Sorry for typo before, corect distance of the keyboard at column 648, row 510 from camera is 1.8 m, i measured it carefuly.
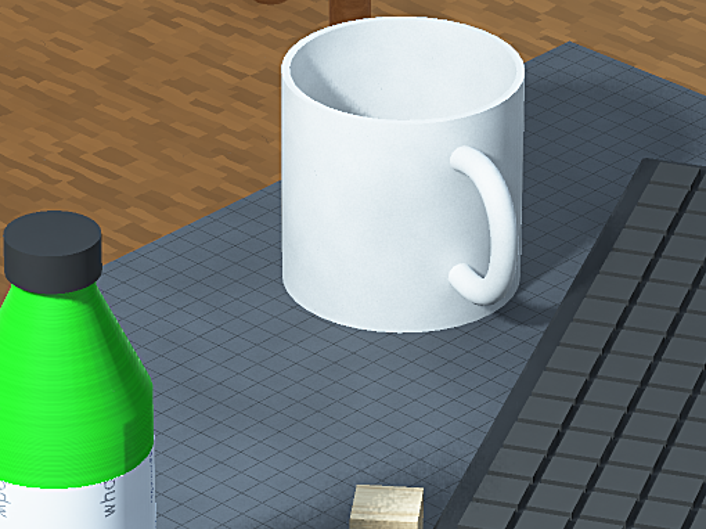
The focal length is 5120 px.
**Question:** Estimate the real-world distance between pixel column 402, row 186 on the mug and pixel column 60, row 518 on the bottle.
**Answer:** I get 0.33 m.

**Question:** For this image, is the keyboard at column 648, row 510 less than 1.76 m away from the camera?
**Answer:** no

